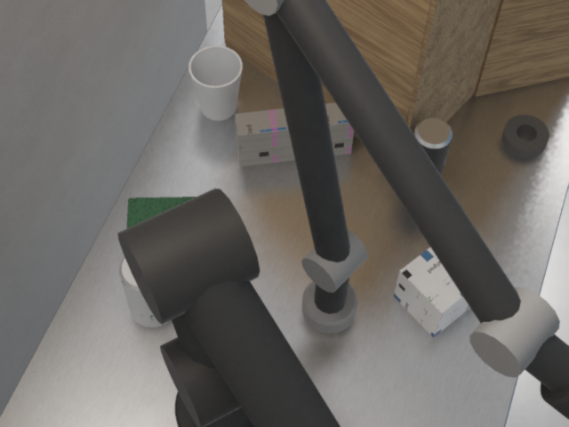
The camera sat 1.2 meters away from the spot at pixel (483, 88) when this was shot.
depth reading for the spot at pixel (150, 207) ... 1.092 meters
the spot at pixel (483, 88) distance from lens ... 1.2 meters
